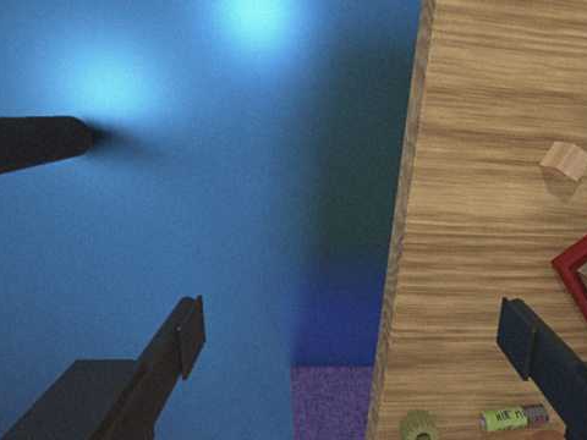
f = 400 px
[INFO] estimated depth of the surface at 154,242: 1010 millimetres
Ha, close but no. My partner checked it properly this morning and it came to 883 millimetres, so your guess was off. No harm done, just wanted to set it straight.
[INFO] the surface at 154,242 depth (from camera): 883 millimetres
